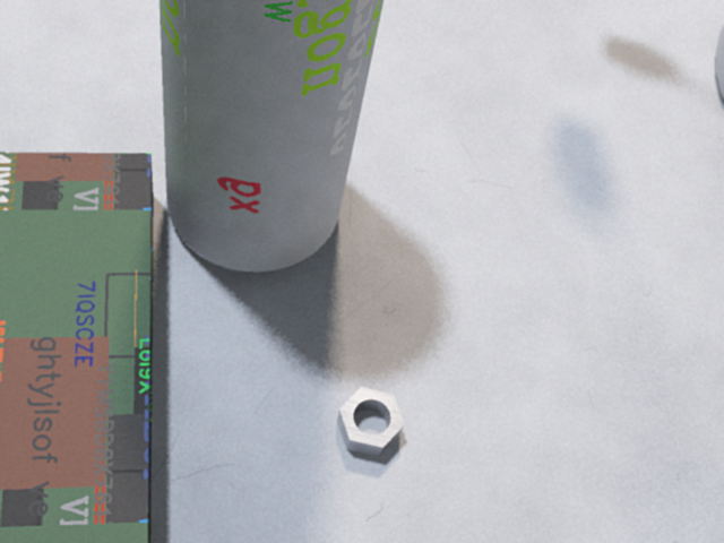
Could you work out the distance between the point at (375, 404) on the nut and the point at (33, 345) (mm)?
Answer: 95 mm.
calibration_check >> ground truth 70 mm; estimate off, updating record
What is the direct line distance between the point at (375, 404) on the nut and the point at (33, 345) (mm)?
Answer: 70 mm.
